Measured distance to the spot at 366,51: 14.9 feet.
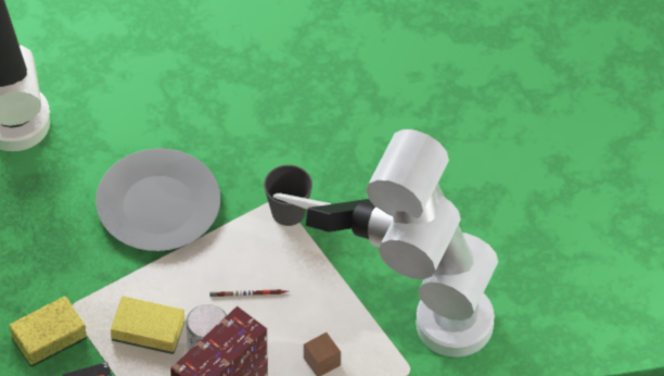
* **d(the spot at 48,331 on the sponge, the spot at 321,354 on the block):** 1.1 feet
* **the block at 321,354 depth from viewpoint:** 13.9 feet
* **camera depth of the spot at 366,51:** 14.9 feet
